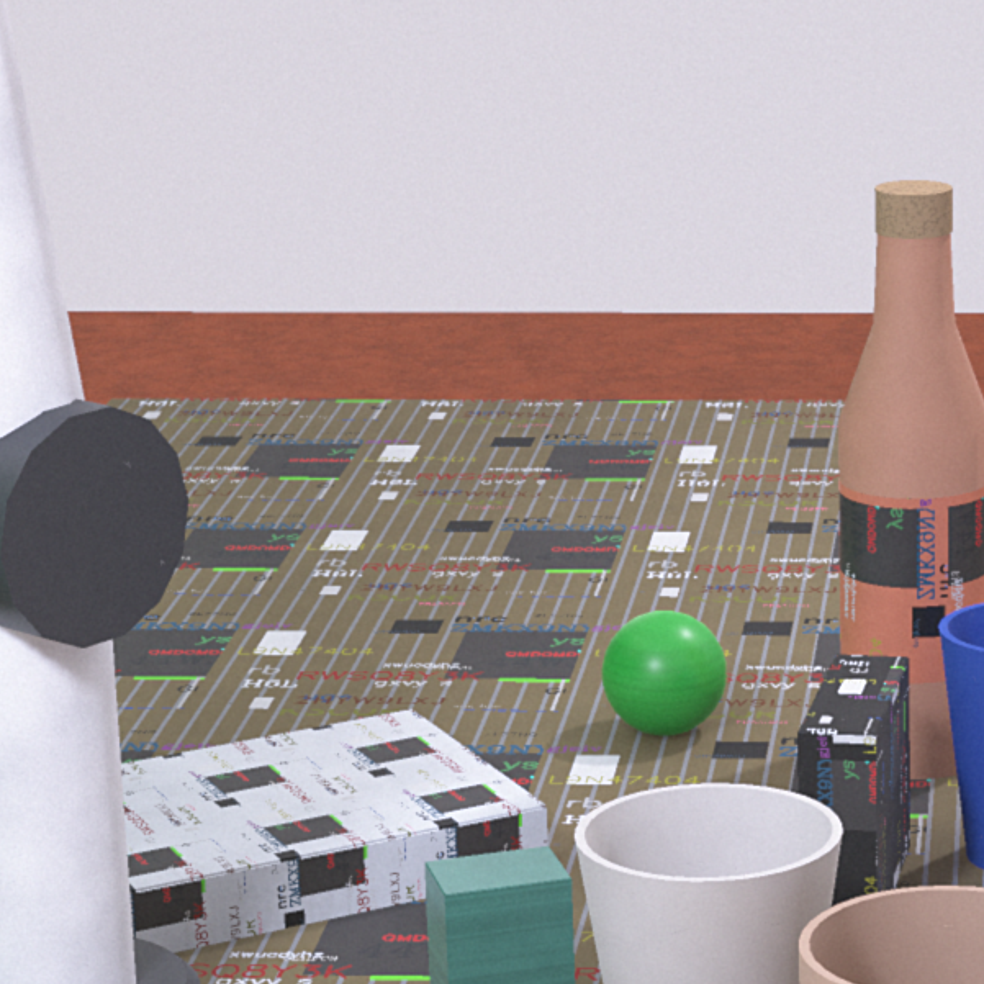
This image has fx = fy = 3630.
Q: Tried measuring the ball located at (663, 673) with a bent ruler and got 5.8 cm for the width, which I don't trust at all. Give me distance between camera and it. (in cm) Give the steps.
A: Actual size ≈ 4.9 cm
Edge pixels: (603, 672), (726, 672)
Size in the image = 726 - 603 = 123 px
Distance from the camera = focal length * actual size / size in the image = 3630 * 4.9 / 123 = 144.6 cm
